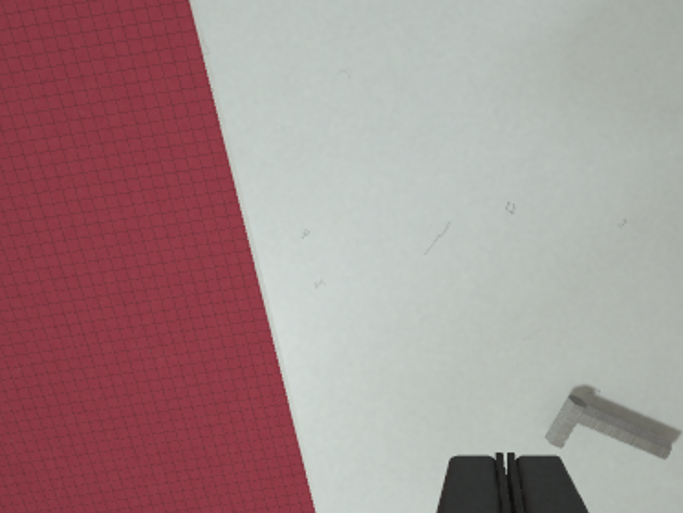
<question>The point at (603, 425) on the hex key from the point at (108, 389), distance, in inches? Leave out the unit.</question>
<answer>32.7</answer>
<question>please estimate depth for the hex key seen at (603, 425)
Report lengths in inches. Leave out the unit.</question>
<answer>7.9</answer>
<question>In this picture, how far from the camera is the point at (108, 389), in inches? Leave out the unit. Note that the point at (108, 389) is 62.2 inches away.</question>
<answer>62.2</answer>
